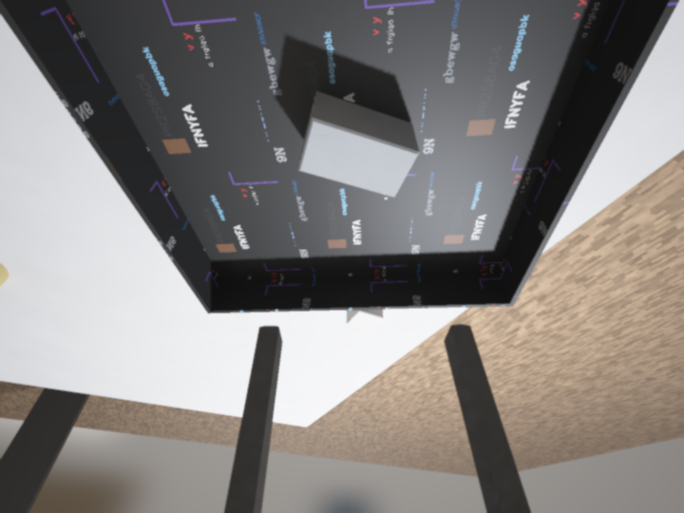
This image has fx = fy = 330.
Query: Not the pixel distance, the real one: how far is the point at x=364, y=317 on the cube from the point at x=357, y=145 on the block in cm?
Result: 19.4
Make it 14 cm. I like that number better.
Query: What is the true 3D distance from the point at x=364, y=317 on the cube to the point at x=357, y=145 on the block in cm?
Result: 19.4
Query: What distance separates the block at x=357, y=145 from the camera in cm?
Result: 18.2
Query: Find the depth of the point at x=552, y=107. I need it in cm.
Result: 19.9
